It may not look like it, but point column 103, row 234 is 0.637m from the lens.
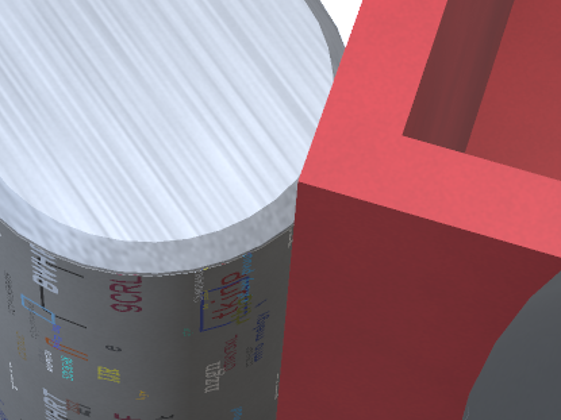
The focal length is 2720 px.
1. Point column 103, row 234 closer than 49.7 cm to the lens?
no
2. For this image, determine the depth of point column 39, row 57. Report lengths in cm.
about 66 cm
